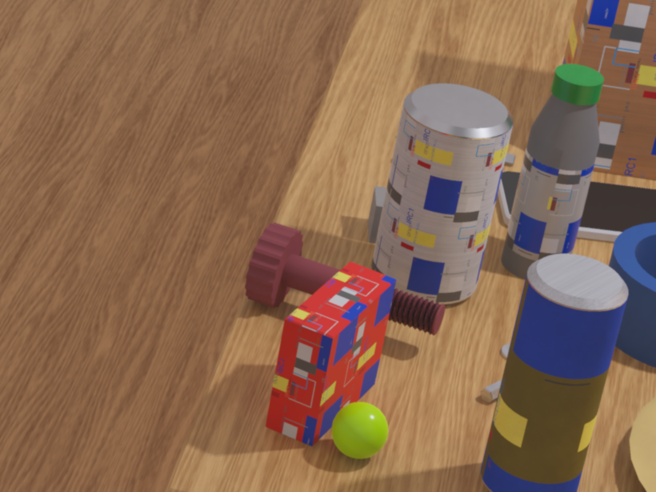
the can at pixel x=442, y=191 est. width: 0.07 metres.
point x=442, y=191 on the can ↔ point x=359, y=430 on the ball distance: 0.19 metres.
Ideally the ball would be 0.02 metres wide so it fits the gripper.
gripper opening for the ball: 0.03 metres.
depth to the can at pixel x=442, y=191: 1.42 metres.
